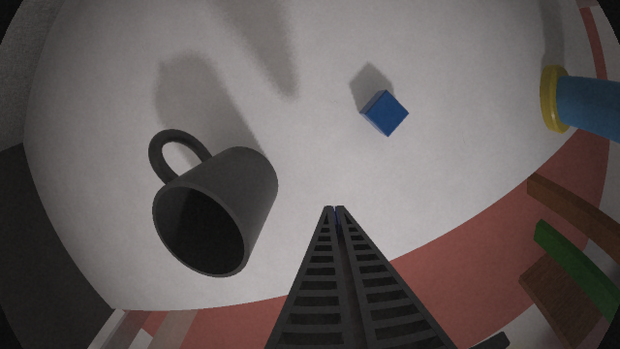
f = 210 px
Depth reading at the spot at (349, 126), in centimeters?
Maybe 16 centimeters.
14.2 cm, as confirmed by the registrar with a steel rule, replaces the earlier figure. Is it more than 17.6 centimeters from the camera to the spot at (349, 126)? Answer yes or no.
No.
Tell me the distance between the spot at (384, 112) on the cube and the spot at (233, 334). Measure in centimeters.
Straight line: 233.8 centimeters.
